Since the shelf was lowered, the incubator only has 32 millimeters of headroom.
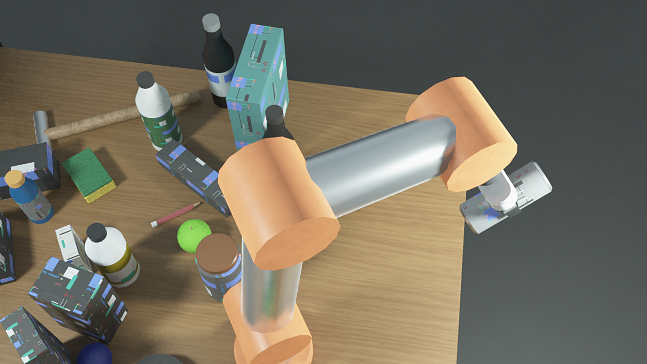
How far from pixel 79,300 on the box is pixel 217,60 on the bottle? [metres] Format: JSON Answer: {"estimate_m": 0.511}
